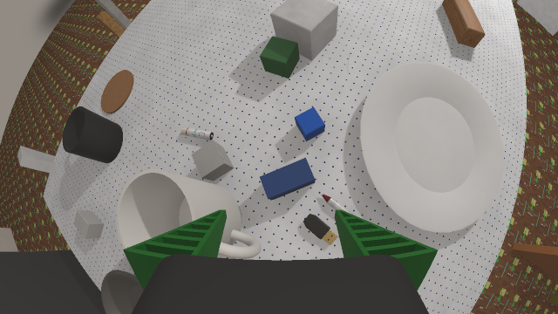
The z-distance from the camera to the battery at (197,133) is 26 centimeters.
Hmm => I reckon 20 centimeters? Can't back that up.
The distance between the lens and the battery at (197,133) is 26 centimeters.
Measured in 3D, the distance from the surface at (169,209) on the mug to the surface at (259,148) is 13 centimeters.
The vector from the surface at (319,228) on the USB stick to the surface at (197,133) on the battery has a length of 18 centimeters.
